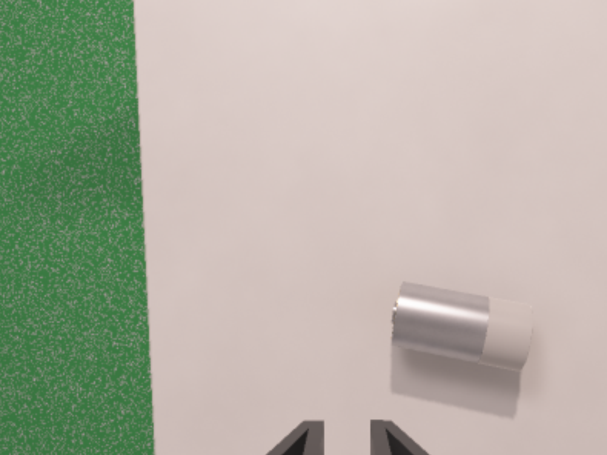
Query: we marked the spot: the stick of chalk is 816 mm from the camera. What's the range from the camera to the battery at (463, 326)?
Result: 176 mm
